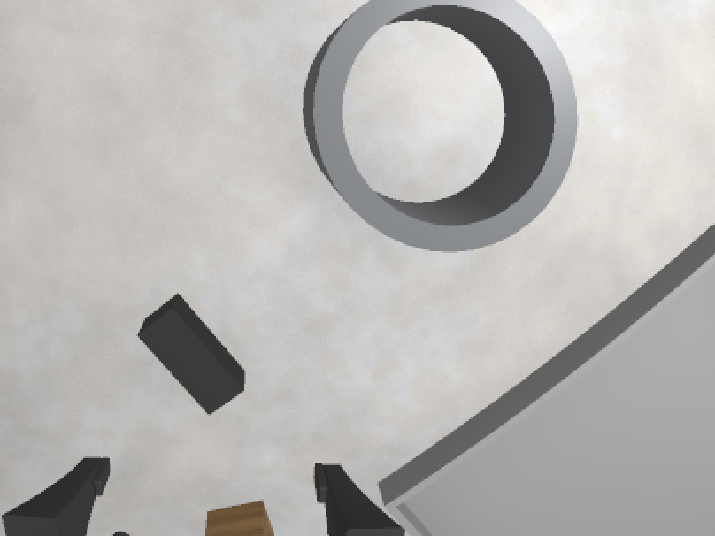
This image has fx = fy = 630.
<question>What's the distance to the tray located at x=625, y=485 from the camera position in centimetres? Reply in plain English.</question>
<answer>Seen from the camera, the tray located at x=625, y=485 lies at a depth of 32.3 centimeters.</answer>
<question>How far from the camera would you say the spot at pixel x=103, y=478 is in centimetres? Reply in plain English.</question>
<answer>The camera sees the spot at pixel x=103, y=478 at a depth of 16.3 centimeters.</answer>
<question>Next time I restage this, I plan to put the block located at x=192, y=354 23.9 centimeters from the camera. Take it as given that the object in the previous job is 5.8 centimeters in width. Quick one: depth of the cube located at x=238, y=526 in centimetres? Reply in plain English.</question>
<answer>The distance between the lens and the cube located at x=238, y=526 is 27.6 centimeters.</answer>
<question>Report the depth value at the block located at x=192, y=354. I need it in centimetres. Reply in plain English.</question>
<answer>The scene depth at the block located at x=192, y=354 is 24.7 centimeters.</answer>
